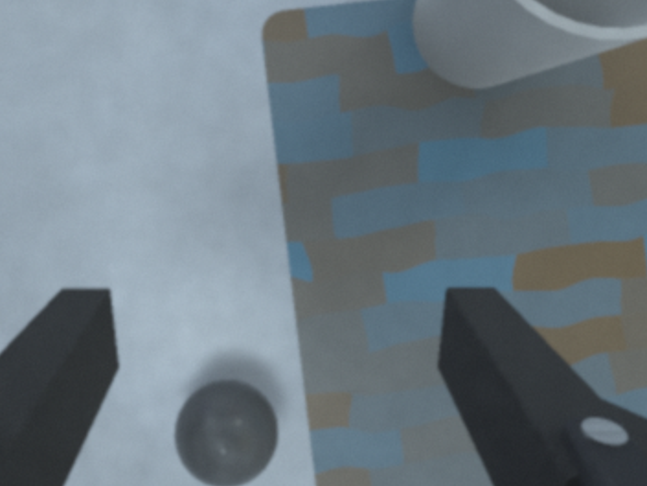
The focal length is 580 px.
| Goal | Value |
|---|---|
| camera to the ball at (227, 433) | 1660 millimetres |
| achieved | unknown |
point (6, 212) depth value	227 millimetres
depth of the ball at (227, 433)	200 millimetres
